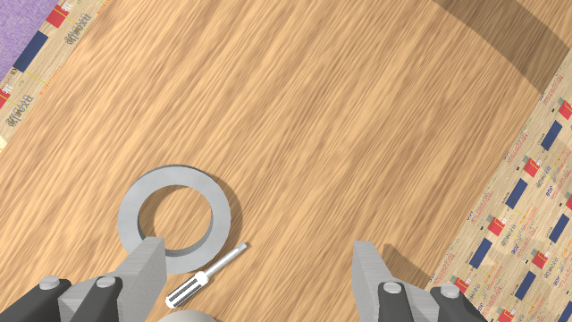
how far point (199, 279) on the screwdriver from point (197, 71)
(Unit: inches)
8.8 inches.
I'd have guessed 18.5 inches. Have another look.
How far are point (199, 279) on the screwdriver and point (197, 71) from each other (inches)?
8.8 inches.
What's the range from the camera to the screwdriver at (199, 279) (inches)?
17.5 inches.
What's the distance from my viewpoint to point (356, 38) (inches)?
19 inches.
